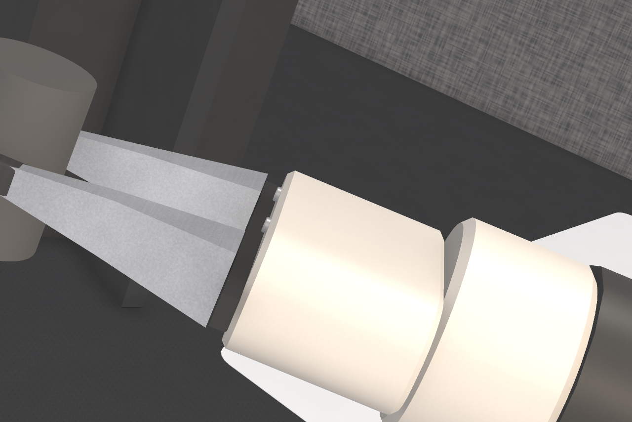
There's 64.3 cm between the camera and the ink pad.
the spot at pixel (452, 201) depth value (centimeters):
311.7
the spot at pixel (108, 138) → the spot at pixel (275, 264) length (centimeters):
9.8
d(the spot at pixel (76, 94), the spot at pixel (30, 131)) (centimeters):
1.8
